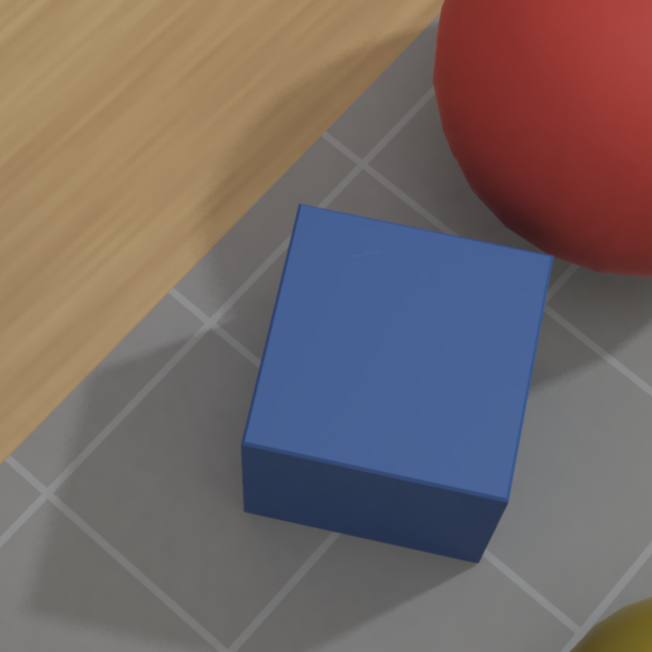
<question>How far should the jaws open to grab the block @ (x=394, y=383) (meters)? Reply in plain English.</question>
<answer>The block @ (x=394, y=383) measures 0.046 m across.</answer>
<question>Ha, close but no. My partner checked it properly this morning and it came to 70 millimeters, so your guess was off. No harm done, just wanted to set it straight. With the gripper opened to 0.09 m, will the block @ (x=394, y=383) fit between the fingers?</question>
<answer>Yes</answer>
